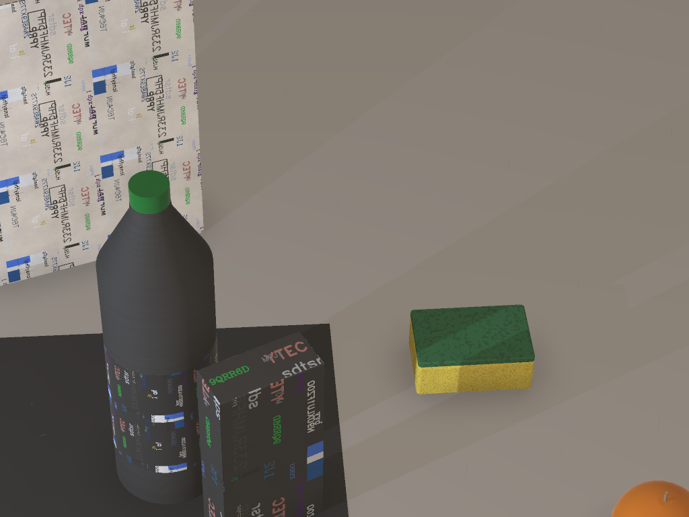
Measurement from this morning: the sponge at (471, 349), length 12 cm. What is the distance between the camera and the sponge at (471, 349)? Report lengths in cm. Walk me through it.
Real size: about 12.0 cm (given)
Edge pixels: (410, 352), (532, 345)
Size in pixels = sqrt((532 - 410)^2 + (352 - 345)^2) = 122 px
Focal length: about 1900 px
Distance = focal length * real size / size in pixels = 1900 * 12.0 / 122 = 186.9 cm
